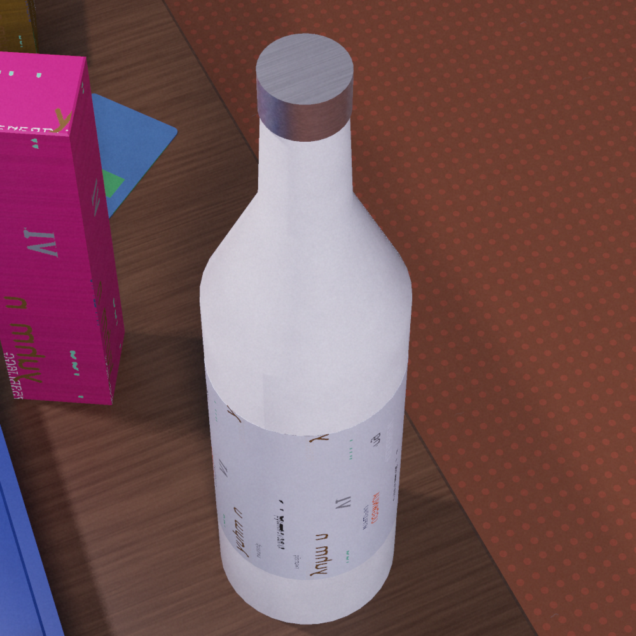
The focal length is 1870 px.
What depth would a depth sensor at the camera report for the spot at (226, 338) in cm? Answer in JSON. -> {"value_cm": 65}
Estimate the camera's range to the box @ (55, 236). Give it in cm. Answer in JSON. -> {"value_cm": 76.1}
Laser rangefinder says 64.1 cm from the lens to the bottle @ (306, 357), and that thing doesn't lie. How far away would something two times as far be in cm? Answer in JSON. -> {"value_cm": 128.2}
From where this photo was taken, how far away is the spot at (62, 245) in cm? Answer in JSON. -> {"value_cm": 76.6}
